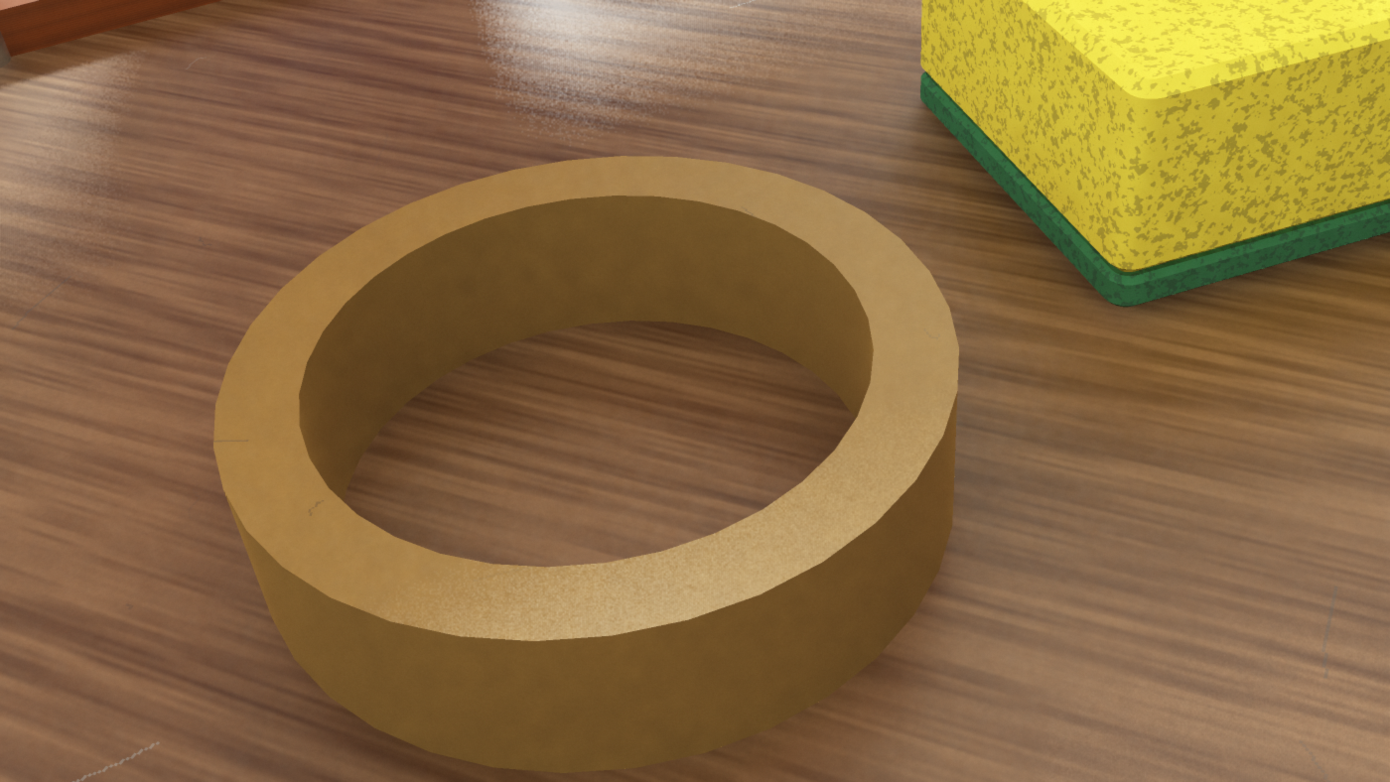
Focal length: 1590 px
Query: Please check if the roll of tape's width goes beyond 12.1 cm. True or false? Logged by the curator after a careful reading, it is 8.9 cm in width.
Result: false
